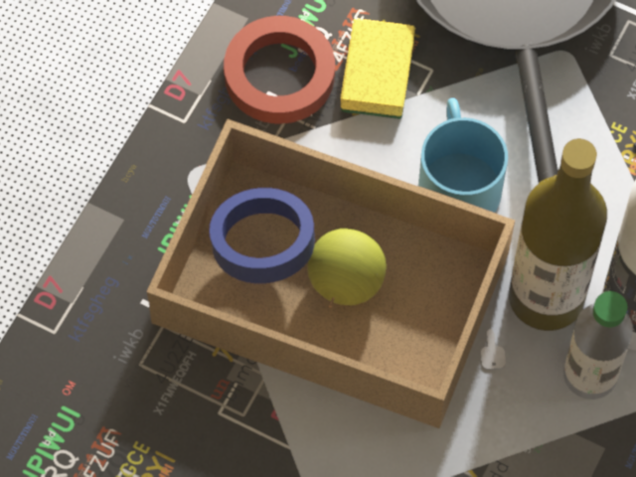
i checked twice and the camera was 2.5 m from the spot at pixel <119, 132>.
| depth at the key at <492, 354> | 1.81 m. |
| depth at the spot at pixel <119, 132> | 2.5 m. |
